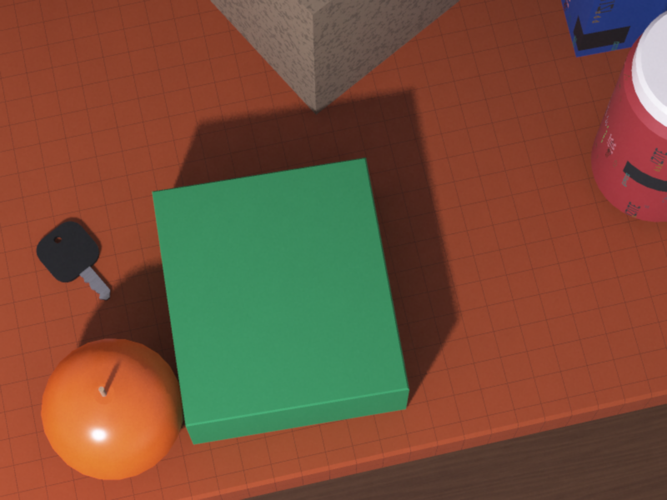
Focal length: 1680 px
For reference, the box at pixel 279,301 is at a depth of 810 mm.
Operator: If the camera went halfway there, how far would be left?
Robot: 405 mm
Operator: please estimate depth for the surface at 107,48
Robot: 900 mm
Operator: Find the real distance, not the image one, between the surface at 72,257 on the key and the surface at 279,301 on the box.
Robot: 121 mm
